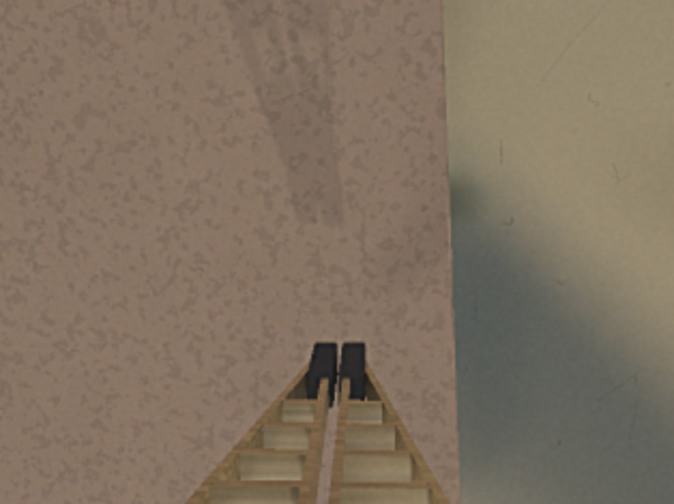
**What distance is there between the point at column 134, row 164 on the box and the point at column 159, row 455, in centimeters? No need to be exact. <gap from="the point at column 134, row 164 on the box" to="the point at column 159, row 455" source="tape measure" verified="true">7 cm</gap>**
7 cm.

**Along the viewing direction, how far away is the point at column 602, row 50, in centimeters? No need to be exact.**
13 cm.

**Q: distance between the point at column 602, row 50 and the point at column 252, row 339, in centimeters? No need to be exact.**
11 cm.

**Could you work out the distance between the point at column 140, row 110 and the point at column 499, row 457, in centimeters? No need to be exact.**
13 cm.

